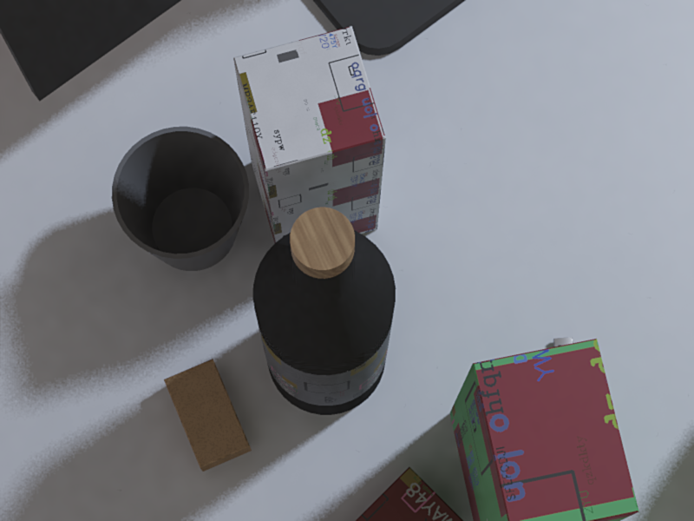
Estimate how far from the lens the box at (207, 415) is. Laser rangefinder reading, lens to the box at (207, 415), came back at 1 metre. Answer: 1 metre
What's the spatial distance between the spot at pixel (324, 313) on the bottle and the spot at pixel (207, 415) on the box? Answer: 0.219 metres
